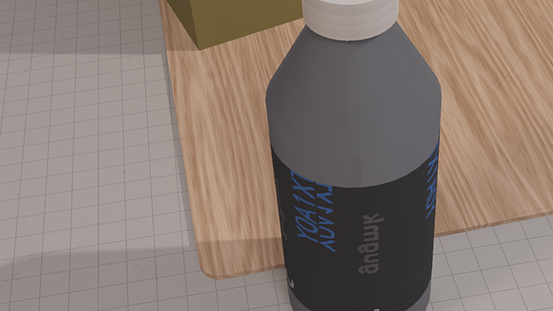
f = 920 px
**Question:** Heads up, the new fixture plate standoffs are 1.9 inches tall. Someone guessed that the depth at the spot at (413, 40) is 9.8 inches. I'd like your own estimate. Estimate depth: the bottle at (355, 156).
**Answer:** 11.4 inches

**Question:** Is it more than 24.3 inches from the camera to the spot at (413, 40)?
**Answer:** nope

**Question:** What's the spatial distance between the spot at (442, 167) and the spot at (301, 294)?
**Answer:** 4.4 inches

